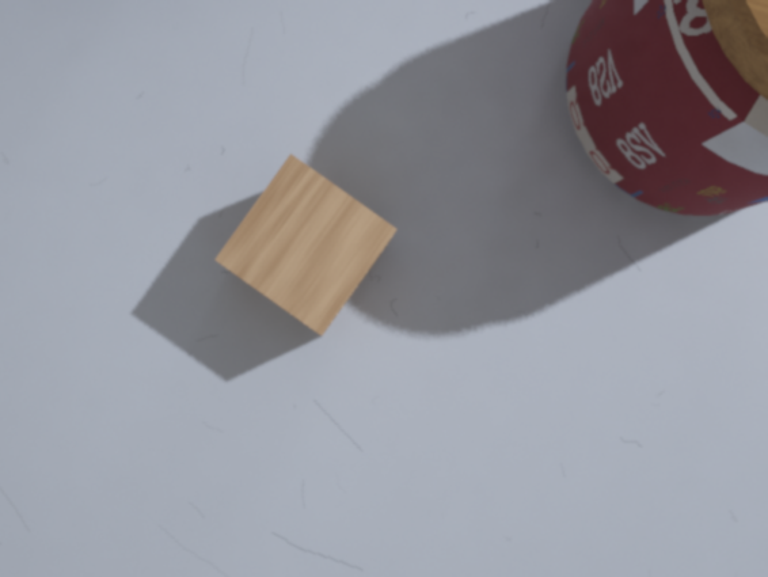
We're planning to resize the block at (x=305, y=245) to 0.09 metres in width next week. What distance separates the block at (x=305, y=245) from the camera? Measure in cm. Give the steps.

Real span ≈ 3.8 cm
Opposite edges: (252, 206), (358, 282)
Span in the image = √((358 - 252)² + (282 - 206)²) = 130 px
Focal length ≈ 890 px
Distance from the camera = focal length × real span / span in the image = 890 × 3.8 / 130 = 26.0 cm
